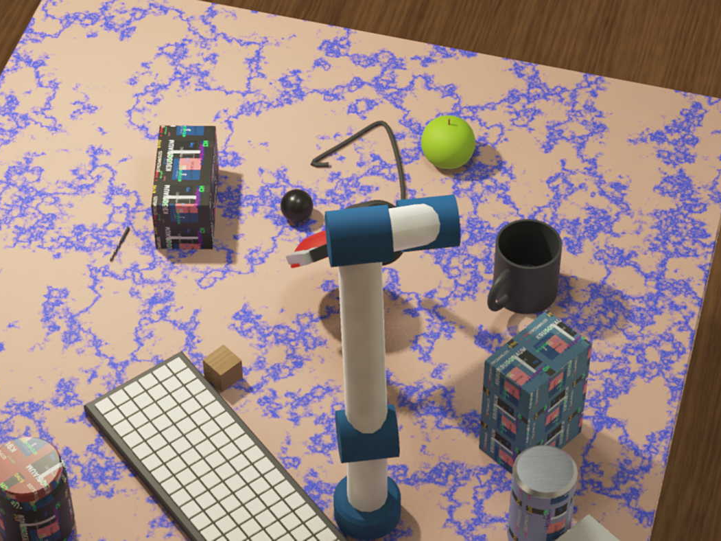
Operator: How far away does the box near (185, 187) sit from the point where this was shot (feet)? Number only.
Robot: 8.2
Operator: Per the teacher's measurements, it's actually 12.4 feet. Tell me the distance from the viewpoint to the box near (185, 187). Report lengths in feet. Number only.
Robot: 12.4
